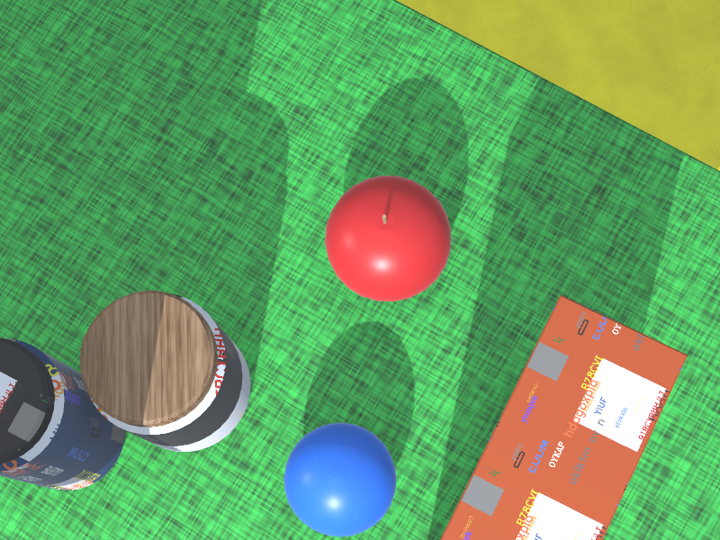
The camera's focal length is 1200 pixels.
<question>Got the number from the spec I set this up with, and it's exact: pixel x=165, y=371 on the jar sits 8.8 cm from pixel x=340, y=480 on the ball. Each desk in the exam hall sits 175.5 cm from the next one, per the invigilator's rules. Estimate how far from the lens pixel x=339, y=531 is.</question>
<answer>52 cm</answer>
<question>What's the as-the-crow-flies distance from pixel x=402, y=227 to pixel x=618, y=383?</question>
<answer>15.5 cm</answer>
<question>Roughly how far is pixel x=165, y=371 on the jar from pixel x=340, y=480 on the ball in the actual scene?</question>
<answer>8.8 cm</answer>
